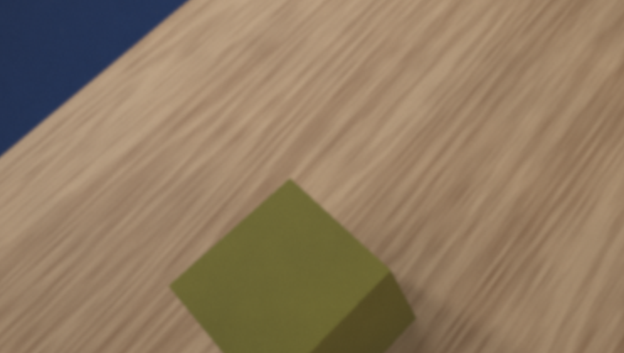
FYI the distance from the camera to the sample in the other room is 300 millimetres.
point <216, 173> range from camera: 263 millimetres
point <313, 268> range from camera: 175 millimetres
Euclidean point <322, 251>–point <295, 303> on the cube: 16 millimetres
